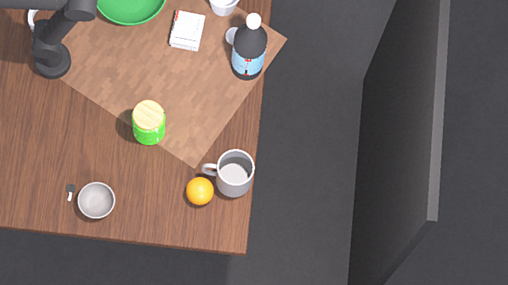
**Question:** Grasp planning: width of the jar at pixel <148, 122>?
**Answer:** approx. 7 cm

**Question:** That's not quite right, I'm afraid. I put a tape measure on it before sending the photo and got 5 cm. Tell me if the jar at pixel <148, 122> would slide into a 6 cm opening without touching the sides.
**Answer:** yep

